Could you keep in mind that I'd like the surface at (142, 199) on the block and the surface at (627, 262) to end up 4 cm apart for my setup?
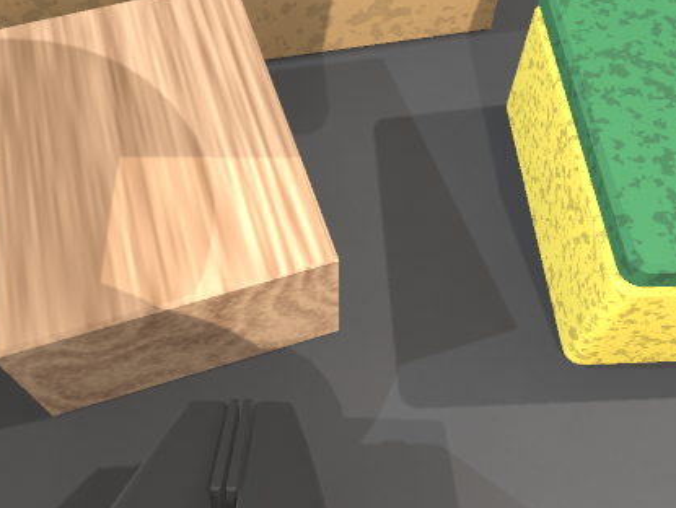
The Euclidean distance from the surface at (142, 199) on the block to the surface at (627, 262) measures 7.2 cm.
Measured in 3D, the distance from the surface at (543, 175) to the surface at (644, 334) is 3.4 cm.
